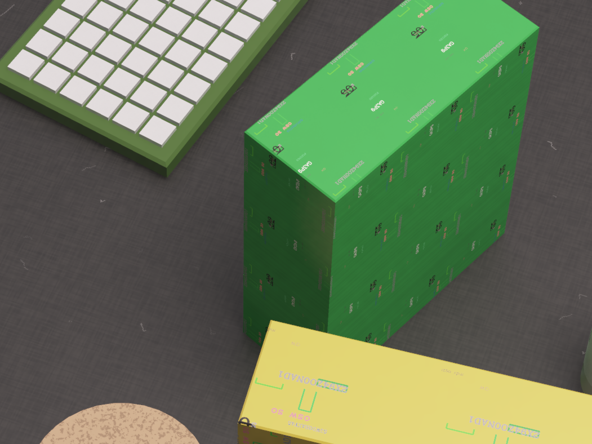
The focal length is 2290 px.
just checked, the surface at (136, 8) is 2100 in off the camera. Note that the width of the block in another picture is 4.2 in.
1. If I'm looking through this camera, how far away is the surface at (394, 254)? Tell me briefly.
About 48.2 in.
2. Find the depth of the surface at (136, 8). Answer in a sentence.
2100 in can't be right. It looks like about 55.6 in.
